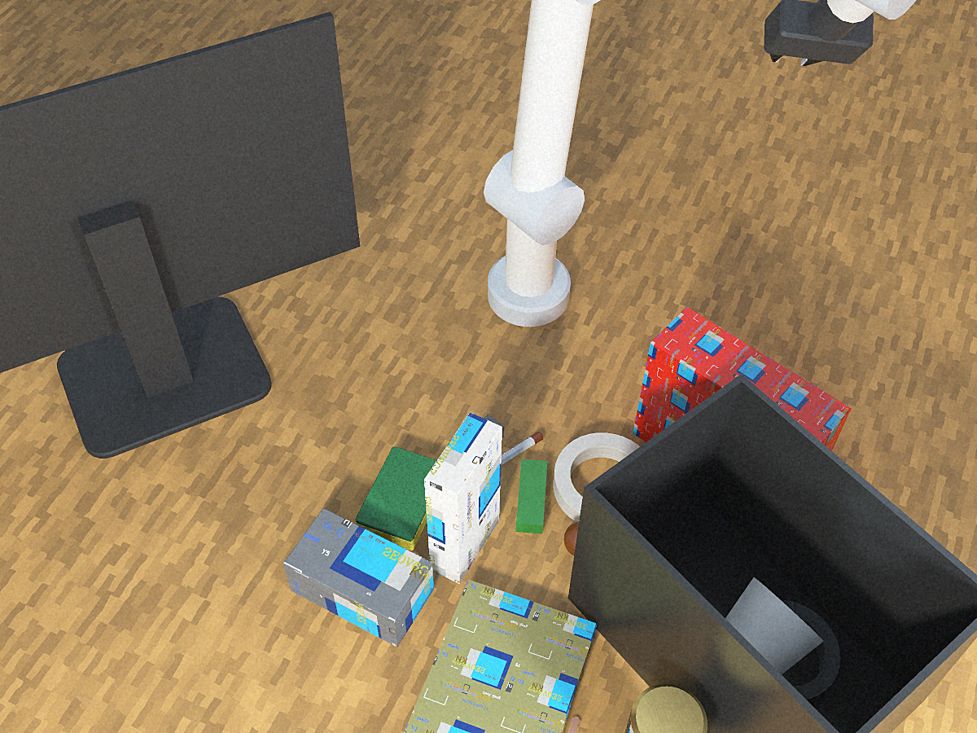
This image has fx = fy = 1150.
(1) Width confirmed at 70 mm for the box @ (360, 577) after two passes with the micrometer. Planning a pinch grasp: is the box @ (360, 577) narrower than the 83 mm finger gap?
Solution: yes
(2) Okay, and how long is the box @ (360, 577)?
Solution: ~108 mm
